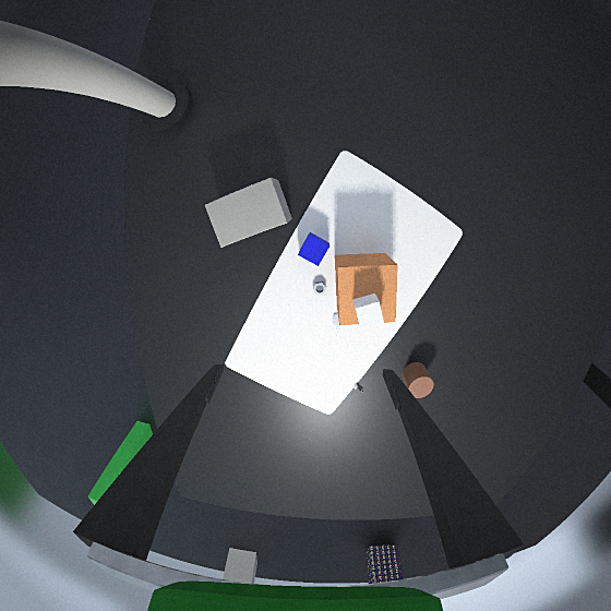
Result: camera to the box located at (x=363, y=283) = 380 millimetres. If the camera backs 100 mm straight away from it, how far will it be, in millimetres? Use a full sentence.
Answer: Going by the figure you gave, it's 480 mm.
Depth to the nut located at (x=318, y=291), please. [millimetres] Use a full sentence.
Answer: Measured from the camera, the nut located at (x=318, y=291) is 463 mm away.
